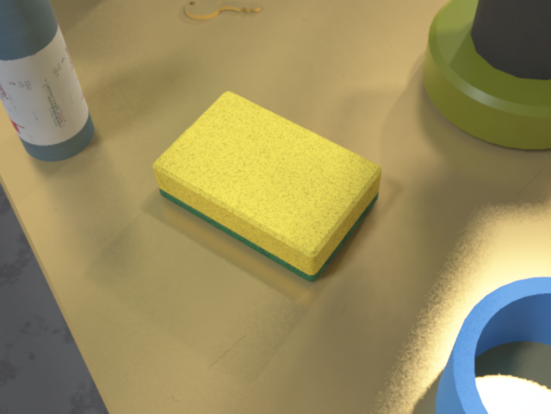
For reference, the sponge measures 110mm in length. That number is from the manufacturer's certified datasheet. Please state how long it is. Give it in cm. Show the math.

Actual size = 11.0 cm, as given
Answer: 11.0 cm
